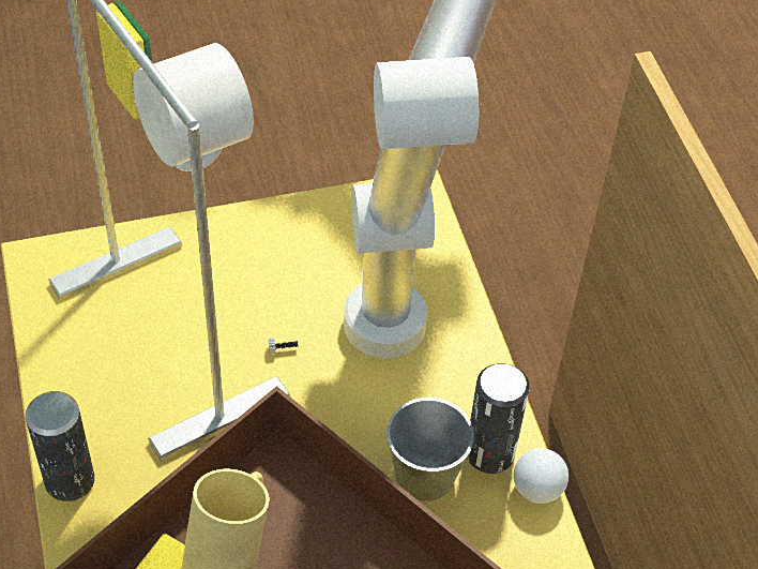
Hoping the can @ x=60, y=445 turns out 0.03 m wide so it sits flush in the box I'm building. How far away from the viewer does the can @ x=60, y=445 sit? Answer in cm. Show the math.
Physical size ~ 5.0 cm
Opposite edges: (36, 452), (86, 440)
Size in pixels = sqrt((86 - 36)**2 + (452 - 440)**2) = 51 px
Focal length ~ 1420 px
Depth = focal length * physical size / size in pixels = 1420 * 5.0 / 51 = 139.2 cm
